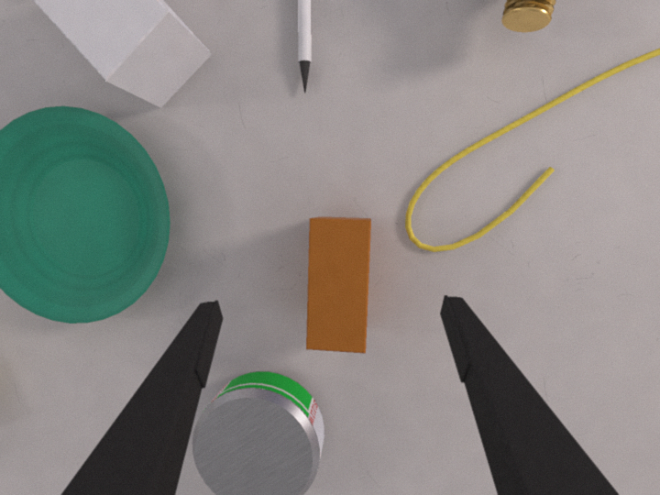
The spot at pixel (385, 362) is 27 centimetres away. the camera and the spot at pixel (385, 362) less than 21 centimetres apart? No.
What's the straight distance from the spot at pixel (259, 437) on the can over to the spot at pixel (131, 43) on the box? 24 centimetres.
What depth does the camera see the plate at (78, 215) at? 28 centimetres.
